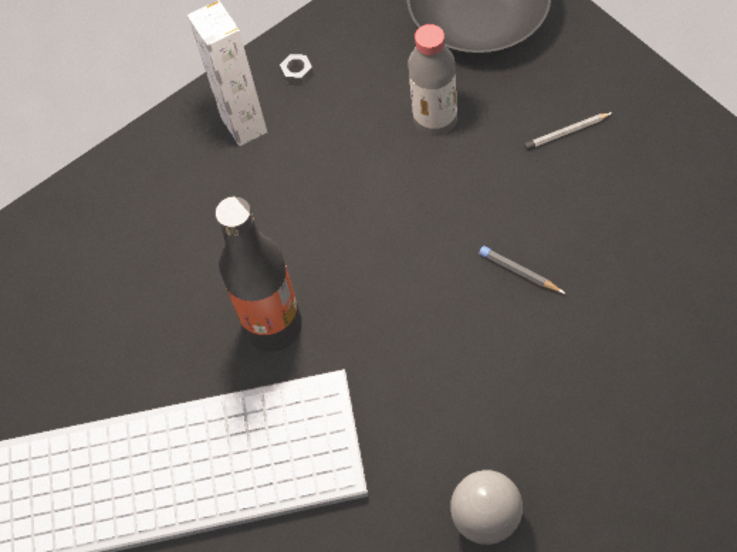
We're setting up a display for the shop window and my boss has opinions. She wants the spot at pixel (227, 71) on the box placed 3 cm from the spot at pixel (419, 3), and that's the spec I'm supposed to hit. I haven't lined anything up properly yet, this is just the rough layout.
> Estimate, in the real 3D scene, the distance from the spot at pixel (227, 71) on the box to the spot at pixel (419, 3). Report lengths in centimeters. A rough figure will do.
28 cm
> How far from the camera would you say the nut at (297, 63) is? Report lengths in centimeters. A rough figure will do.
145 cm
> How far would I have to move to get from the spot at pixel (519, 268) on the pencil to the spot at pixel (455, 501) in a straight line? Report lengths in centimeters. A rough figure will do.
27 cm
